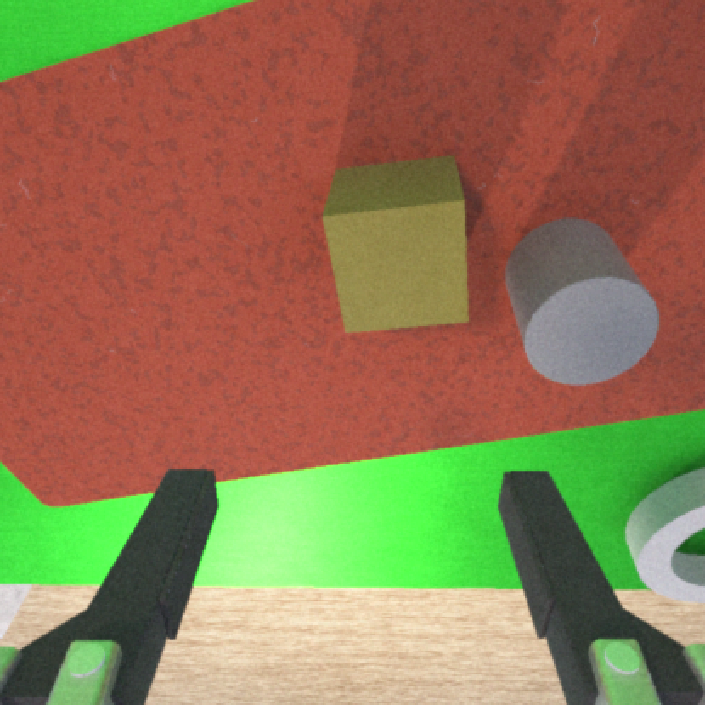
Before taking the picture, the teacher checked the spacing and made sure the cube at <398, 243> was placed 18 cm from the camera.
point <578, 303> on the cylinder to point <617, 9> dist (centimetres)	9.2
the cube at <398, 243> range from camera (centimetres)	18
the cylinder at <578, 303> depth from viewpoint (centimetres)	18.3
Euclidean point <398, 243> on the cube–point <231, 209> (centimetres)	8
